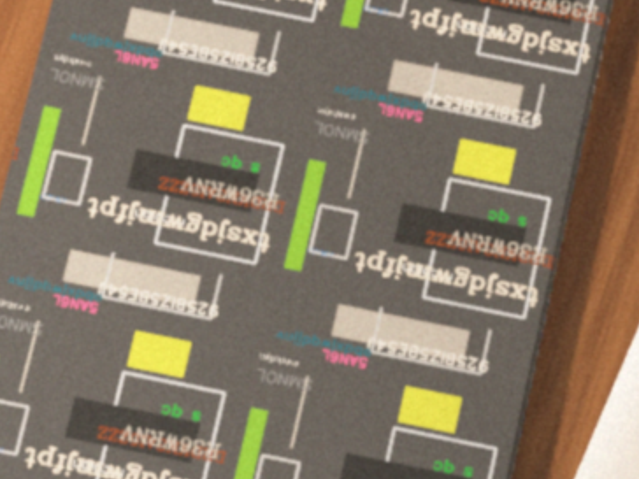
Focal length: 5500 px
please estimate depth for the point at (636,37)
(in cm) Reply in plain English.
About 122.3 cm.
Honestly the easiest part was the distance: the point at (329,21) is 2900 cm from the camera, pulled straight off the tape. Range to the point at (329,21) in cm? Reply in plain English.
About 121.1 cm, going by the photo. Is 2900 cm a typo?
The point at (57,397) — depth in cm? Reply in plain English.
Depth: 117.6 cm.
